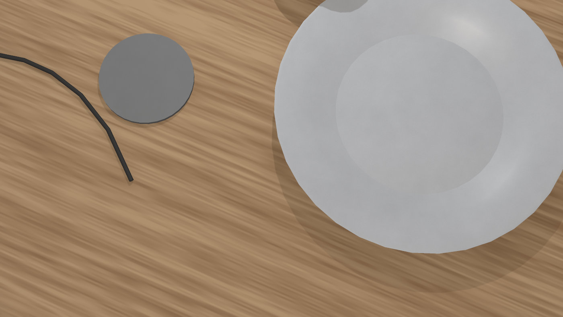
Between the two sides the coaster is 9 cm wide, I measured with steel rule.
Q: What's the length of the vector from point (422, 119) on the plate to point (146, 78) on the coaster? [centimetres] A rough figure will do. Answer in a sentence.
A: I get 26 cm.
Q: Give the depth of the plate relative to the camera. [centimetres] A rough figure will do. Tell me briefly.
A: 78 cm from the camera.
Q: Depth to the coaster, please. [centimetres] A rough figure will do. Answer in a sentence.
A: The depth is 79 cm.
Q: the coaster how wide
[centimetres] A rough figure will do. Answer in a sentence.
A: You said it's 9 cm.
